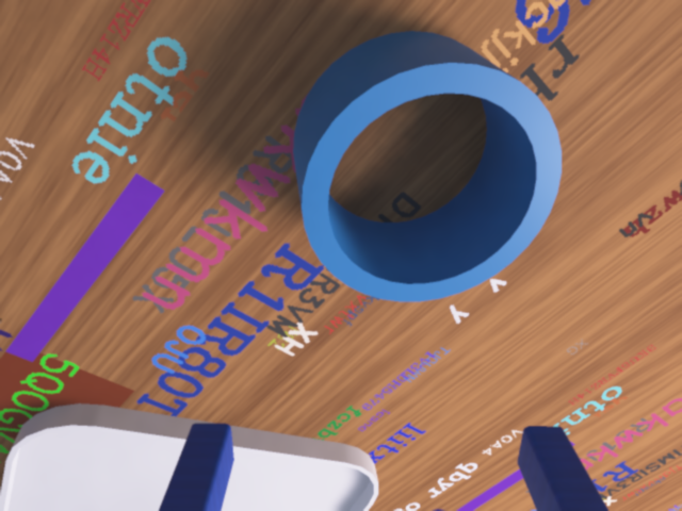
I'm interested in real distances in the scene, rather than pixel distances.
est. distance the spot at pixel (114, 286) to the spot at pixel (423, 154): 6 inches
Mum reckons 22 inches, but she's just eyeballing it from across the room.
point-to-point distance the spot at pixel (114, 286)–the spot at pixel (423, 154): 6 inches
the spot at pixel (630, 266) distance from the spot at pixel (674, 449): 8 inches
